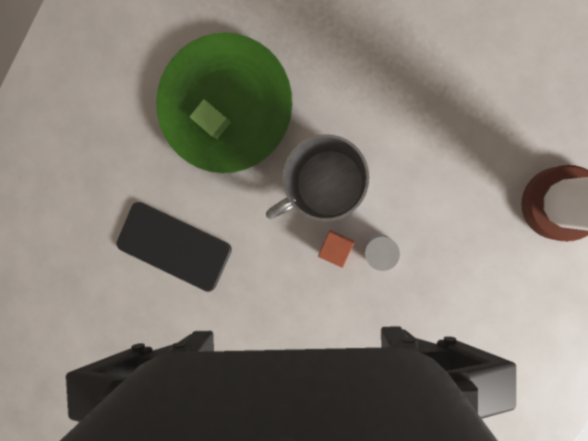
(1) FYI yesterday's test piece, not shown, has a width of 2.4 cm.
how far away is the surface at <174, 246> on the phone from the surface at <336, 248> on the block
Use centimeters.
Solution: roughly 21.2 cm
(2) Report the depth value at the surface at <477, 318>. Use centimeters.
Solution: roughly 46.3 cm
